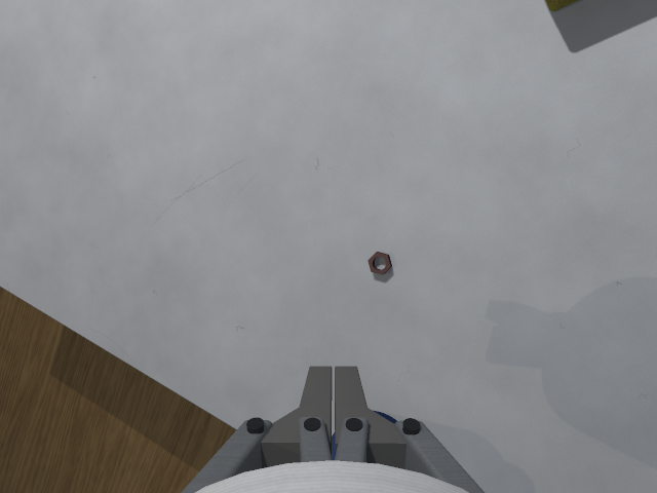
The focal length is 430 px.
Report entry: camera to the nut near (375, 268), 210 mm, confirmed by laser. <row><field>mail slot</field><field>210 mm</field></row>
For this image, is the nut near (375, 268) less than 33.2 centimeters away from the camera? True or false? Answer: True
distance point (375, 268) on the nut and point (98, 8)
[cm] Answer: 22.7 centimeters
